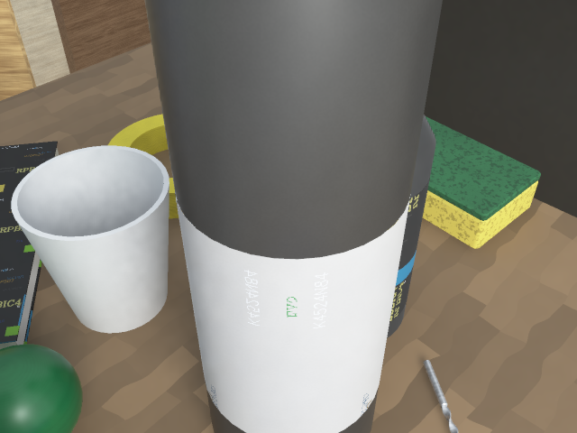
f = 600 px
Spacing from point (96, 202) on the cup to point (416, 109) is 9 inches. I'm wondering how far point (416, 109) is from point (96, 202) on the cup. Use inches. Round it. 9
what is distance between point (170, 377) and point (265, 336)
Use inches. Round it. 5
